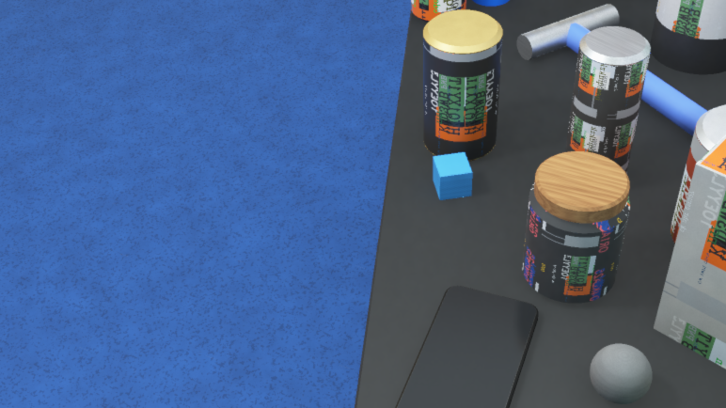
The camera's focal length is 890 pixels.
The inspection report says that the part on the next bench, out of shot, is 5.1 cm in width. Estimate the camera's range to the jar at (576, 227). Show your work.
True size ~ 6.8 cm
Edges: (526, 217), (623, 236)
Apparent size = sqrt((623 - 526)**2 + (236 - 217)**2) = 99 px
Depth = focal length * true size / apparent size = 890 * 6.8 / 99 = 61.1 cm
